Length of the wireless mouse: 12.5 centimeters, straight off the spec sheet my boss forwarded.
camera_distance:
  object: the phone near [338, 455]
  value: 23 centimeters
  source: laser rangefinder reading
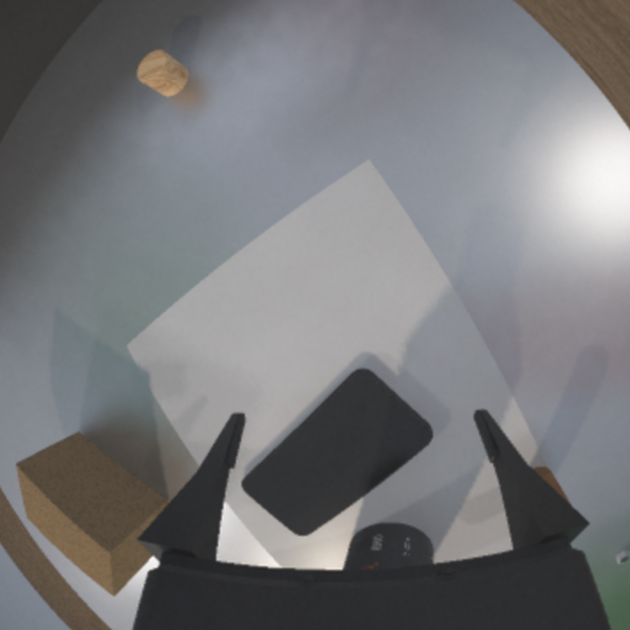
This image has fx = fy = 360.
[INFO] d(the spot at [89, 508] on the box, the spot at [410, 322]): 30.3 centimeters
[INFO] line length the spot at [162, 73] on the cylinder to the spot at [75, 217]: 16 centimeters
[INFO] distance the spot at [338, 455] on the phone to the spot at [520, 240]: 18.2 centimeters
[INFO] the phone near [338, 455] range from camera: 23 centimeters
